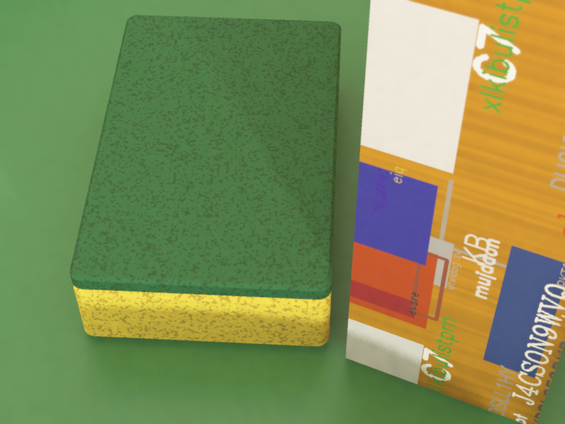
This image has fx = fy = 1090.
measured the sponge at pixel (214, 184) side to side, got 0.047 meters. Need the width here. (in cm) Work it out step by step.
Physical span = 4.7 cm (from the question)
Answer: 4.7 cm
